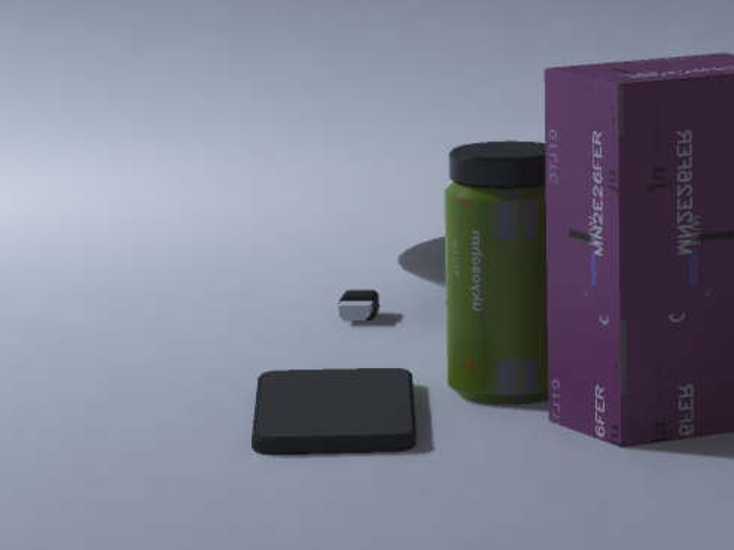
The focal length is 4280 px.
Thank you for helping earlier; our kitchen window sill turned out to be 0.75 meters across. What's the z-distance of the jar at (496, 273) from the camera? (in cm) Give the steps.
True span ≈ 4.9 cm
Edge pixels: (445, 273), (545, 272)
Apparent span = √((545 - 445)² + (273 - 272)²) = 100 px
Depth = focal length × true span / apparent span = 4280 × 4.9 / 100 = 209.7 cm
